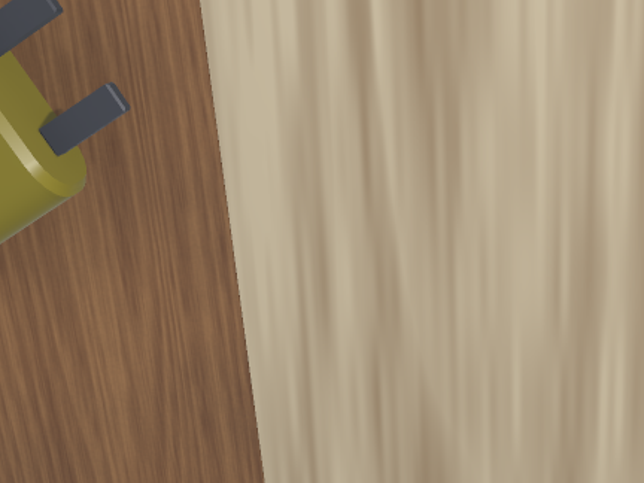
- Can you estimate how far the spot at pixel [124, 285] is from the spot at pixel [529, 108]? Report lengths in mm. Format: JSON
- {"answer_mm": 94}
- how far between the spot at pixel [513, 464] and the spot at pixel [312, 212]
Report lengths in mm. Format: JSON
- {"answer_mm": 72}
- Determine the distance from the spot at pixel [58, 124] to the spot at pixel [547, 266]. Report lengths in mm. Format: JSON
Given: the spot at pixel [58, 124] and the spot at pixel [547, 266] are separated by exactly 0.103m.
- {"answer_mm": 103}
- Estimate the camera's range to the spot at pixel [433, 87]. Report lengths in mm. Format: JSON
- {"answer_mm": 181}
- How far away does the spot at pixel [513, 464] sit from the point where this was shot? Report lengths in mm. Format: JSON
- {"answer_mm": 202}
